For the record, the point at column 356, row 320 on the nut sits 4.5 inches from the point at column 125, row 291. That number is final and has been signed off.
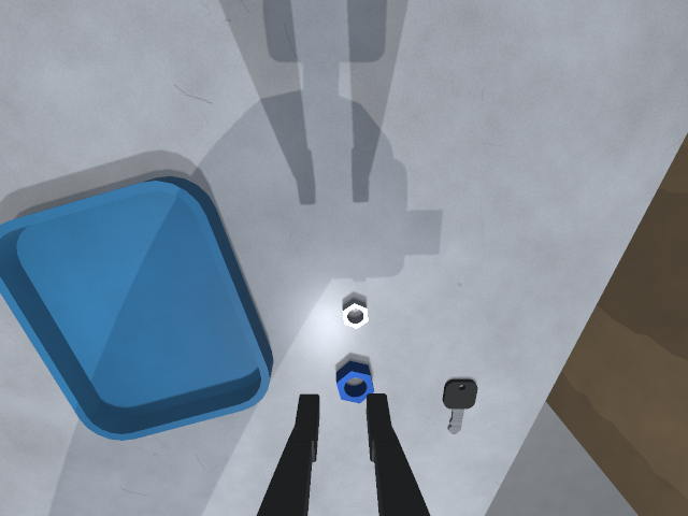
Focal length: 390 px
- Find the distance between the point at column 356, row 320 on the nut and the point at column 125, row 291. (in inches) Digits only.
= 4.5
